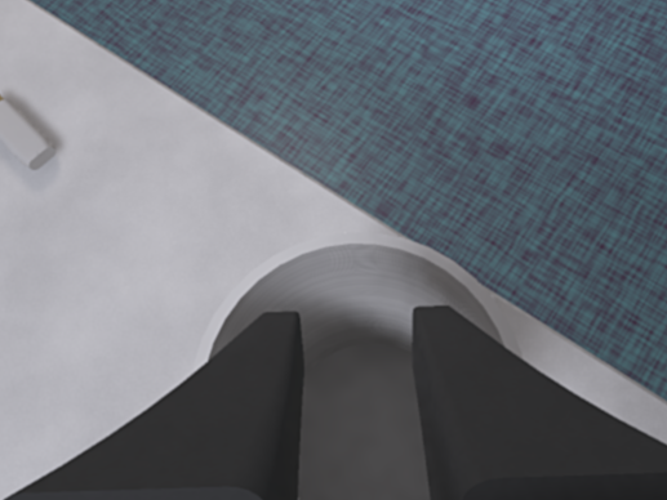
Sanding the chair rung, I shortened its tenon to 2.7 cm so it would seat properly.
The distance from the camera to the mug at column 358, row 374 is 25.2 cm.
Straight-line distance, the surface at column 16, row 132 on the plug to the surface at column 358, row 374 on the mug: 20.4 cm.
